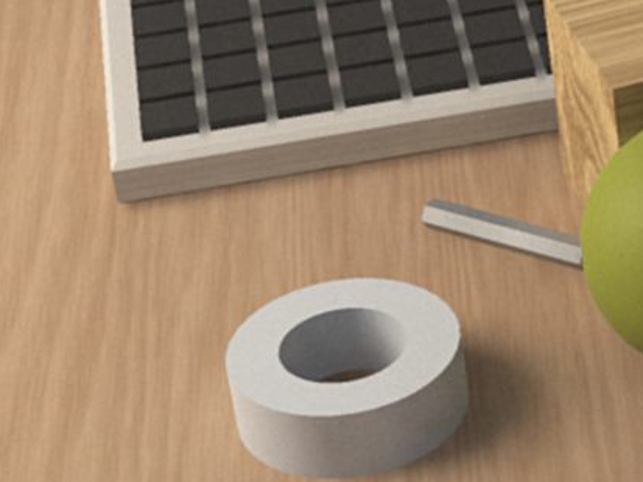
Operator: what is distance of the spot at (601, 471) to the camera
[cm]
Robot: About 76.7 centimetres.
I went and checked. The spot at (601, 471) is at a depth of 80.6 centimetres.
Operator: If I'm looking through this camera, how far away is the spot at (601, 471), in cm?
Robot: 80.6 centimetres.
